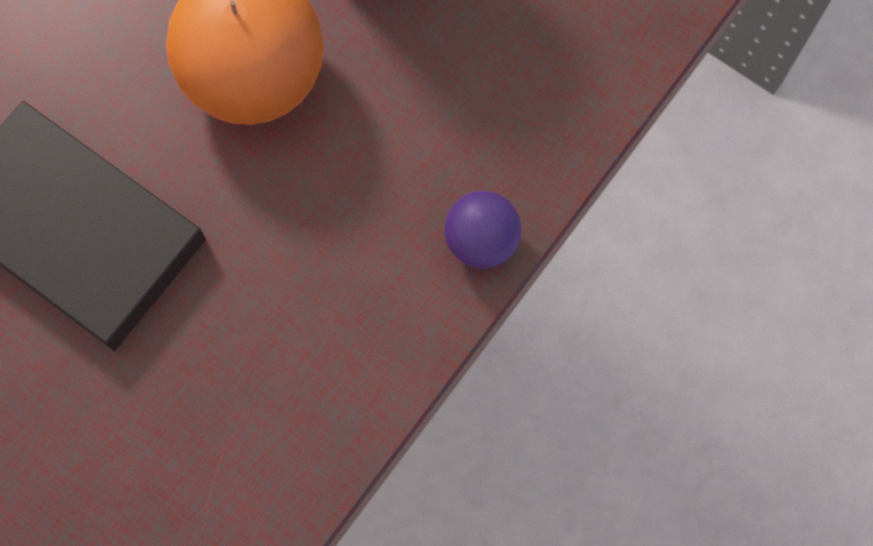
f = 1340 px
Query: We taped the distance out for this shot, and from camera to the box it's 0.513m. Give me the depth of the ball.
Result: approx. 0.498m
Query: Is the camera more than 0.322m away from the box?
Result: yes
